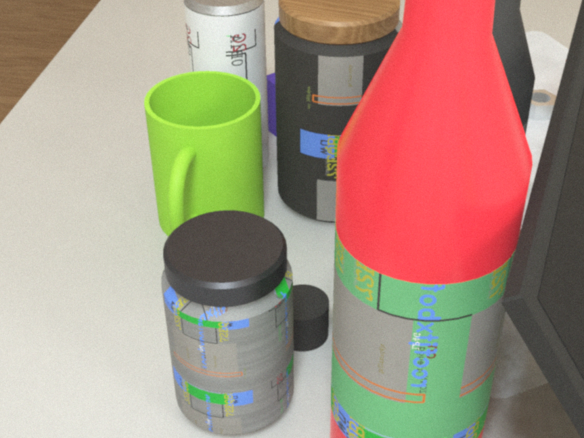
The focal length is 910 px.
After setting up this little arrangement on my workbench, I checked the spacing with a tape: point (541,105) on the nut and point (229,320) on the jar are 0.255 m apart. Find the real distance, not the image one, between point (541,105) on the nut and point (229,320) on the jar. Based on your figure, 0.255 m.
